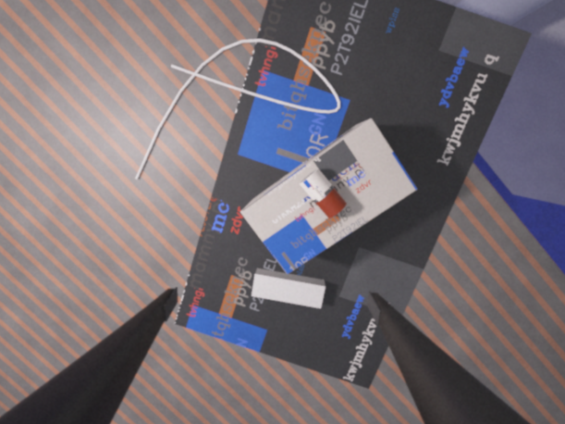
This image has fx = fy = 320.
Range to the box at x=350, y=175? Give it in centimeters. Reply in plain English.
35.1 centimetres, roughly.

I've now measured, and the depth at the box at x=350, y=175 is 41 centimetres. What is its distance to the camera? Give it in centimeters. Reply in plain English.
The answer is 41 centimetres.

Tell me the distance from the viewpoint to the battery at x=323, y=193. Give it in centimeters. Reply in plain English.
The camera is 38.6 centimetres from the battery at x=323, y=193.

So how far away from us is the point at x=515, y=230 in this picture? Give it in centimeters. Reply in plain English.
That's 52.6 centimetres.

